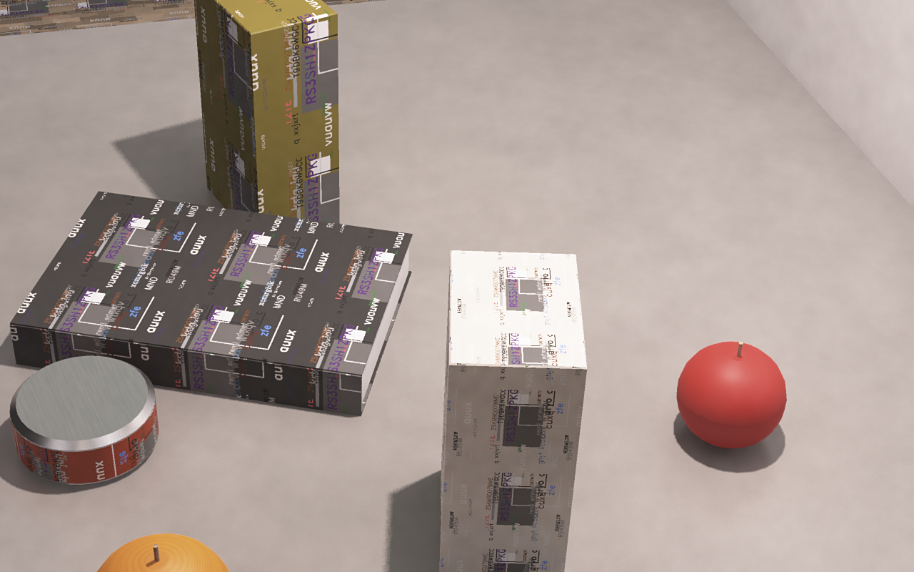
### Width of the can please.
83 millimeters.

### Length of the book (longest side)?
232 millimeters.

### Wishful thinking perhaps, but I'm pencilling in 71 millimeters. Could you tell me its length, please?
232 millimeters.

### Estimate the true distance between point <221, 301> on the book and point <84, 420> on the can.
136 millimeters.

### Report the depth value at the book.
1014 millimeters.

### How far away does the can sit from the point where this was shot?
915 millimeters.

